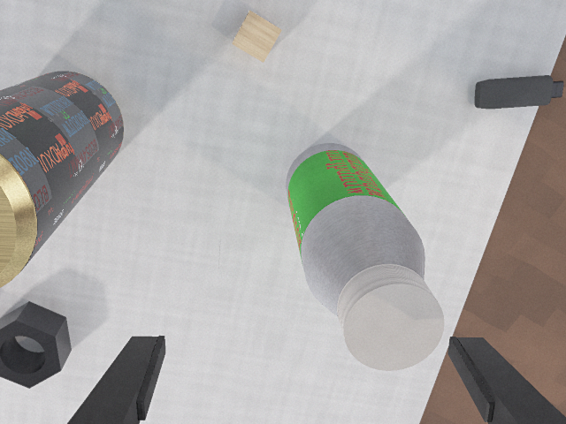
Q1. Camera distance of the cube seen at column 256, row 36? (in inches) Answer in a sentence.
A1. The distance from the camera to the cube seen at column 256, row 36 is 9.9 inches.

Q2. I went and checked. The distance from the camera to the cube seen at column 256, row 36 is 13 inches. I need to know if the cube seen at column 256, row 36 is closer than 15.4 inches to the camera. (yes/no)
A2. yes

